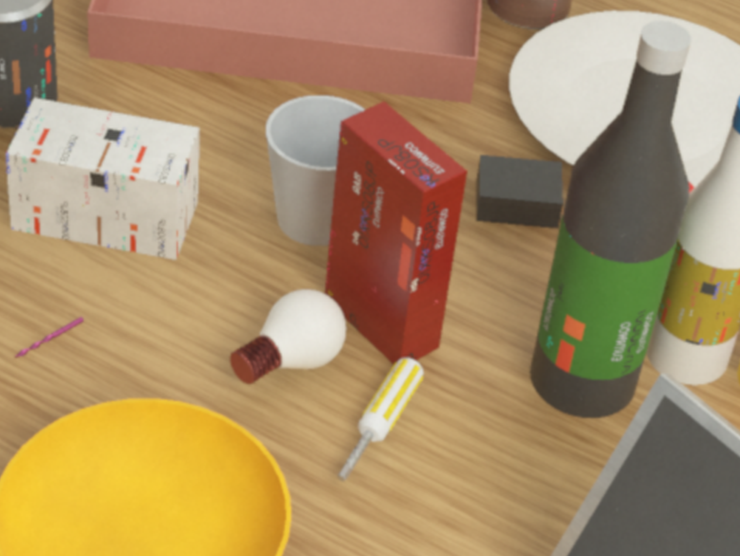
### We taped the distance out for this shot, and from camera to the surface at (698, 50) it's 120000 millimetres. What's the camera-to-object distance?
Roughly 1556 millimetres. The 120000 millimetres figure must have the wrong number or unit.

